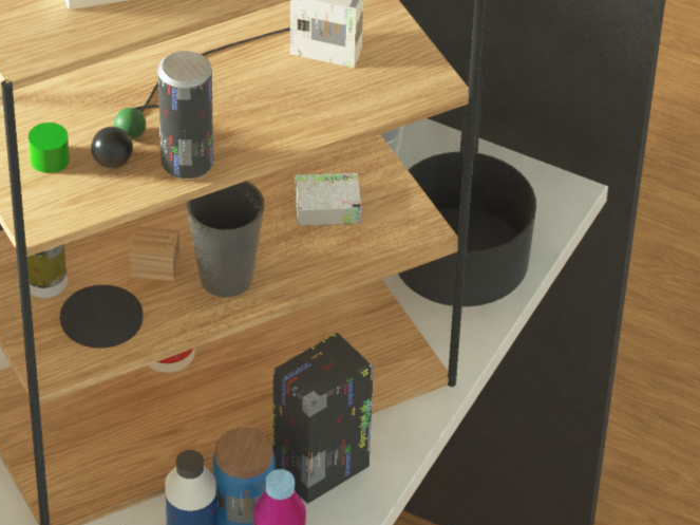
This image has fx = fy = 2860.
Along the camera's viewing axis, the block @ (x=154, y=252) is 3.08 meters out.
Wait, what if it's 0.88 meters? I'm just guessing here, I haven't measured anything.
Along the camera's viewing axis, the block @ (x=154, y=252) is 3.08 meters out.
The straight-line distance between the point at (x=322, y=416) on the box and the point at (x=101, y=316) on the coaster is 0.26 meters.
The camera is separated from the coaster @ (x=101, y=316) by 3.05 meters.
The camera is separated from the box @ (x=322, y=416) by 3.1 meters.
